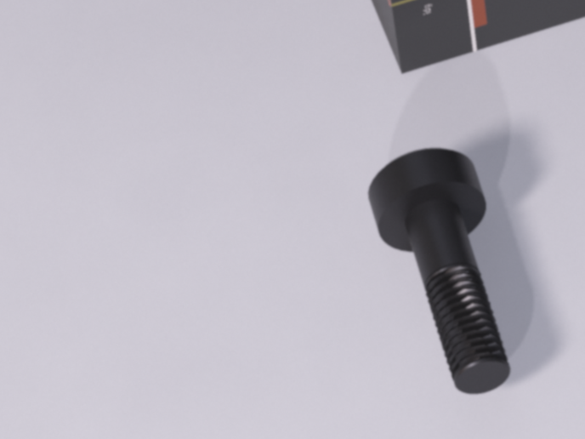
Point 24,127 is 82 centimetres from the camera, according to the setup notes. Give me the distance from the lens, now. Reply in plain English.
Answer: 82 centimetres.
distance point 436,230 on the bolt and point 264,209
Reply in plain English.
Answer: Straight line: 4.6 centimetres.
